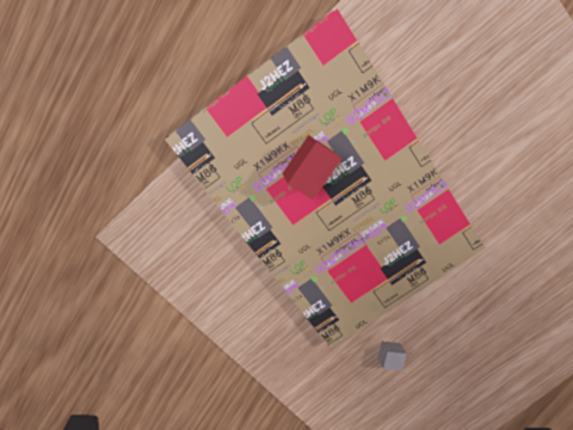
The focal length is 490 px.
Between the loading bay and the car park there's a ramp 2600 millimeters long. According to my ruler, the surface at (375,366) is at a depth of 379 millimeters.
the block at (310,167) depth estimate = 285 millimeters
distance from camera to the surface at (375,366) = 379 millimeters
